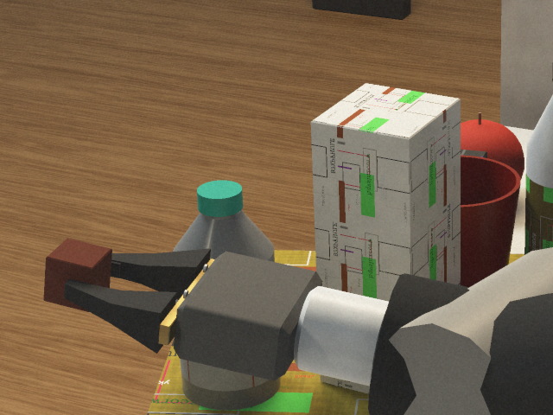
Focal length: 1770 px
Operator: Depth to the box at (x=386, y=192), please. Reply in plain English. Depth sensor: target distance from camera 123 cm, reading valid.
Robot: 123 cm, as you mentioned.
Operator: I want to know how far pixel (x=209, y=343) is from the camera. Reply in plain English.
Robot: Depth: 100.7 cm.
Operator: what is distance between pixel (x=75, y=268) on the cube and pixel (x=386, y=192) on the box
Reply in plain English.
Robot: Straight line: 27.3 cm.
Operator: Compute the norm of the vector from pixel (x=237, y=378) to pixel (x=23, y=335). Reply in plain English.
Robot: 210.4 cm
